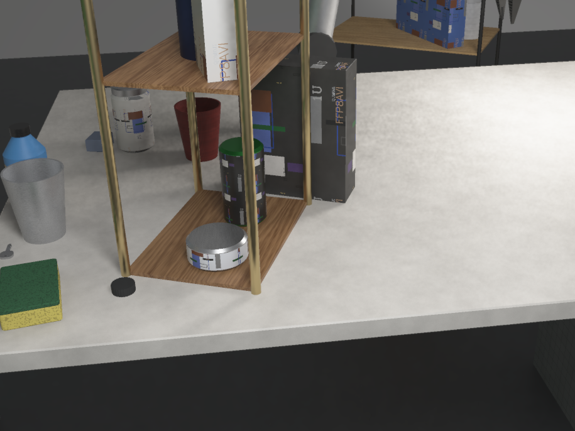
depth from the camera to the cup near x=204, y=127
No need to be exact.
The camera is 136 centimeters from the cup near x=204, y=127.
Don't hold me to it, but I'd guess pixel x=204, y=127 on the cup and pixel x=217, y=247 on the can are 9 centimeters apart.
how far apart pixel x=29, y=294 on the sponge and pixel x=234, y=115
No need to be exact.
They're about 74 centimeters apart.
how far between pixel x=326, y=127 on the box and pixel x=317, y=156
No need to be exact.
Around 5 centimeters.
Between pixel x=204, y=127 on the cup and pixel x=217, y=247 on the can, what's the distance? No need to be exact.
Roughly 38 centimeters.
